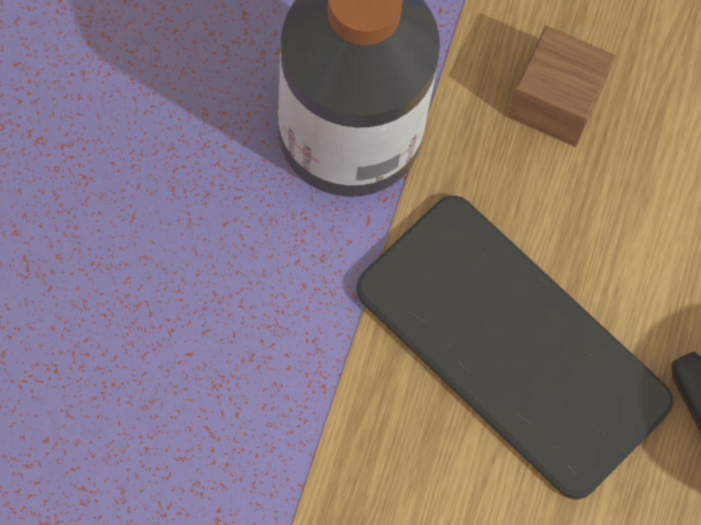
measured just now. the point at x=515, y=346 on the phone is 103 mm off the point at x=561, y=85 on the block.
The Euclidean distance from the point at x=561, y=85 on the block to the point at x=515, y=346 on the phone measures 103 mm.
